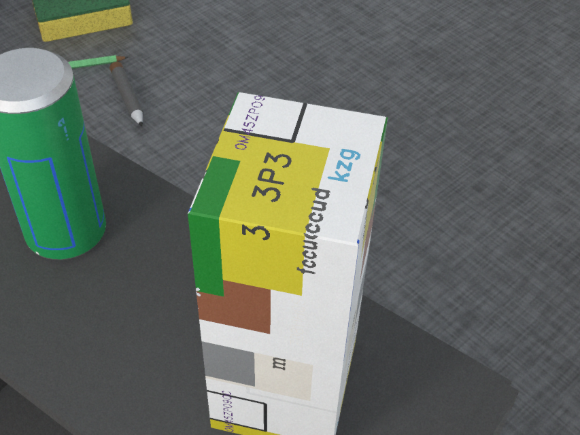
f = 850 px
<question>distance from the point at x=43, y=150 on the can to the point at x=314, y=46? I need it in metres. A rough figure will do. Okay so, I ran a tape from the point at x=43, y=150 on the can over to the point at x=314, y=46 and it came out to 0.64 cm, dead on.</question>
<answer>I think there's been a mix-up: it looks like 0.64 m, not 0.64 cm.</answer>
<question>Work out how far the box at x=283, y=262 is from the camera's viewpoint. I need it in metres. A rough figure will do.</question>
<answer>0.34 m</answer>
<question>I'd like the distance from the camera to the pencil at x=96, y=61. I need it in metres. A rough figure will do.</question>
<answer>1.02 m</answer>
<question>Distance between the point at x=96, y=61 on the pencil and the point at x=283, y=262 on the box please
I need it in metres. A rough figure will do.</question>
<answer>0.75 m</answer>
